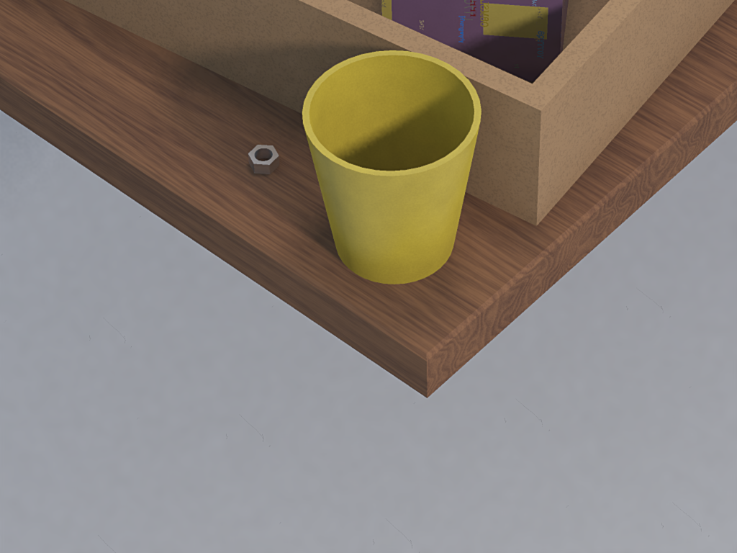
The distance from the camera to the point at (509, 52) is 47.4 in.
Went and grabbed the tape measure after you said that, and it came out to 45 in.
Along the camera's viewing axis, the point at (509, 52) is 45 in out.
